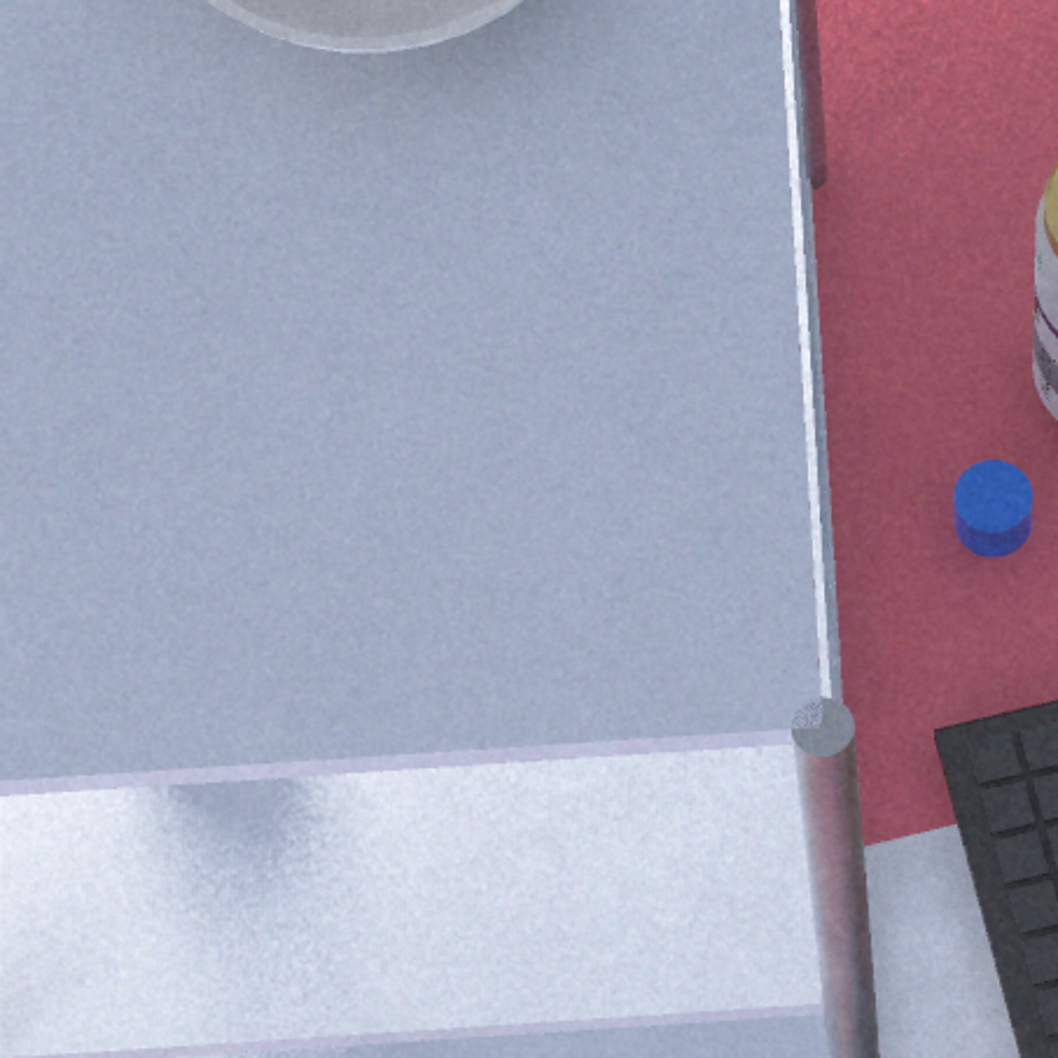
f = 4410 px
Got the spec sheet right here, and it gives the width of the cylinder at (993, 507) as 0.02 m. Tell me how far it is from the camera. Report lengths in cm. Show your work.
Actual size = 2.0 cm, as given
Edge pixels: (956, 509), (1031, 509)
Size in the image = 1031 − 956 = 75 px
Distance = focal length × actual size / size in the image = 4410 × 2.0 / 75 = 117.6 cm
